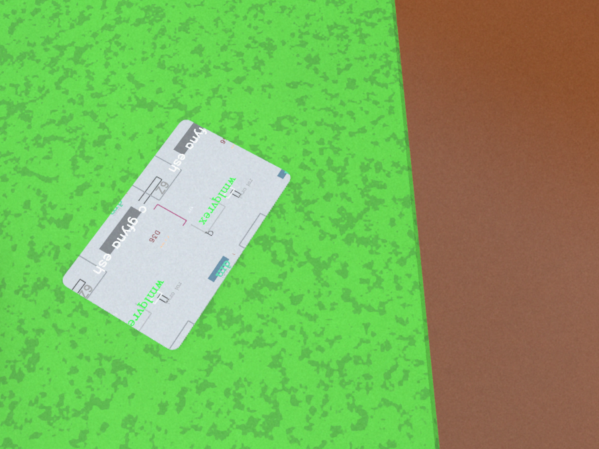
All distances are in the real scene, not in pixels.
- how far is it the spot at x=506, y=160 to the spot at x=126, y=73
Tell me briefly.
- It's about 1003 mm.
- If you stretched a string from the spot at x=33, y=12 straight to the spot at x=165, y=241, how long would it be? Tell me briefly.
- About 132 mm apart.
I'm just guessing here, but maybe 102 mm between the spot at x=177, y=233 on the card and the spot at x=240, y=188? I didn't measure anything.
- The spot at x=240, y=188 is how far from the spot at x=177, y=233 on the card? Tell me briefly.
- It comes to 32 mm.
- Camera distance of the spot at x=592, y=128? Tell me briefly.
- The depth is 1265 mm.
